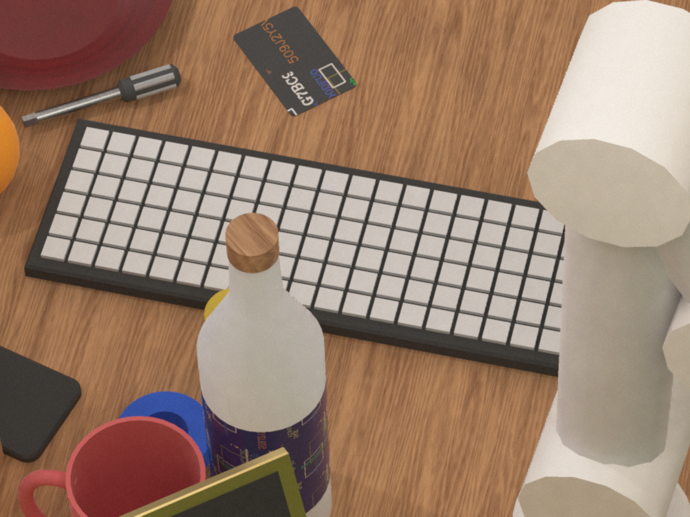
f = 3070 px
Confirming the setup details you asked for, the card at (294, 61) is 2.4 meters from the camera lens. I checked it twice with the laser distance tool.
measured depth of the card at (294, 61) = 2.4 meters
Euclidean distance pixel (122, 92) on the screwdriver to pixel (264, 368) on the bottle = 0.5 meters
